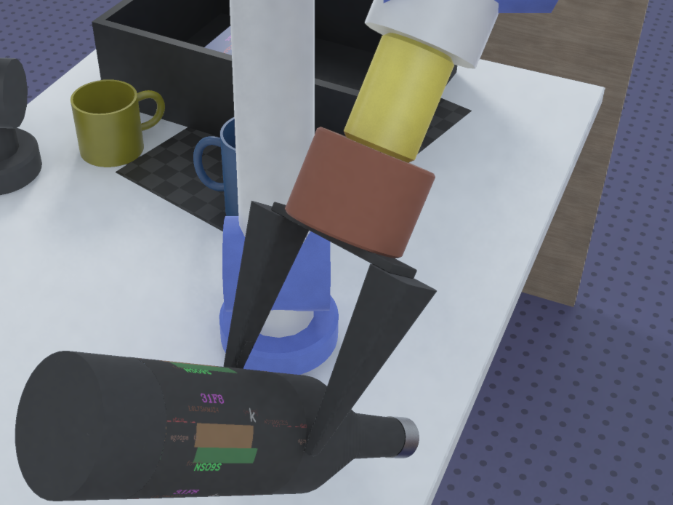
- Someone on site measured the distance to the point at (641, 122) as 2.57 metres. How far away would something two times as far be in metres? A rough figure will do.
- Going by the figure you gave, it's 5.14 metres.
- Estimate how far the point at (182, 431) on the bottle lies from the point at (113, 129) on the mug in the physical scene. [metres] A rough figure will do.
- 0.76 metres
